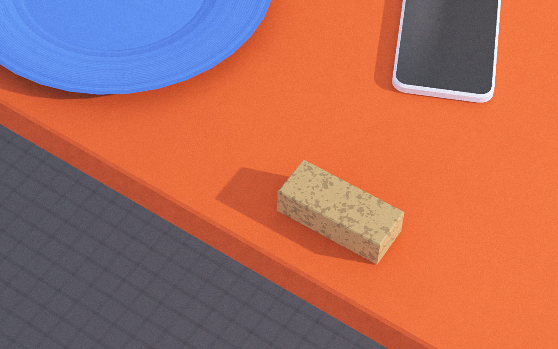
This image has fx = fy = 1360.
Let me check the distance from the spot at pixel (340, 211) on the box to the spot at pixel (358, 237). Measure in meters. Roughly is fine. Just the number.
0.02
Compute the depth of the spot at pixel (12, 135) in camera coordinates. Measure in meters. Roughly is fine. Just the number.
2.07
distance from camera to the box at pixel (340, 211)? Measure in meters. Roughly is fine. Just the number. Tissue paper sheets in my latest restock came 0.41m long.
0.85
